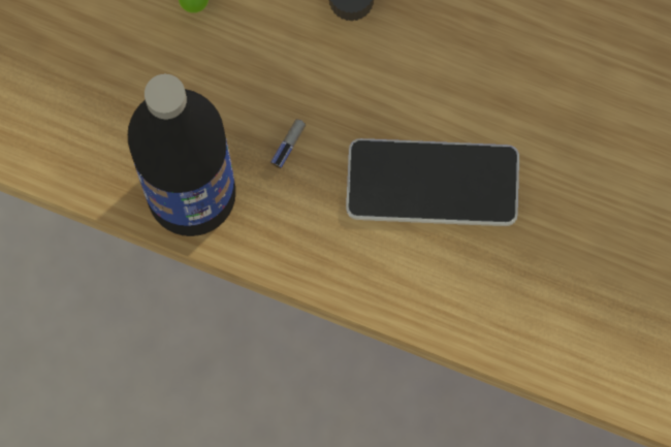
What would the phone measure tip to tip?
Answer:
0.14 m
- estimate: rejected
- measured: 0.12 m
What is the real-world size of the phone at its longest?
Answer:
0.12 m
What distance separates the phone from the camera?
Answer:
1.85 m
